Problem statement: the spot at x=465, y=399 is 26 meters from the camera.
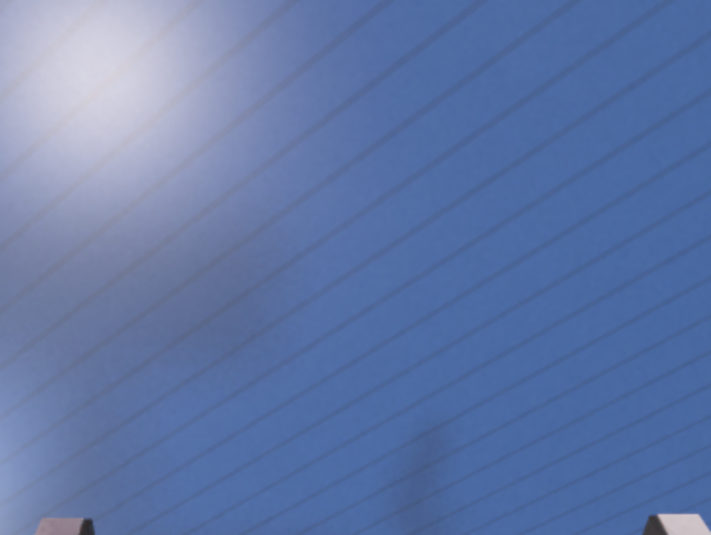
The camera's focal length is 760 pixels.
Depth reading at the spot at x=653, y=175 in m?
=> 0.15 meters.
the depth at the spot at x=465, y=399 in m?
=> That 26 meters doesn't fit this picture. I'd estimate 0.177 meters.
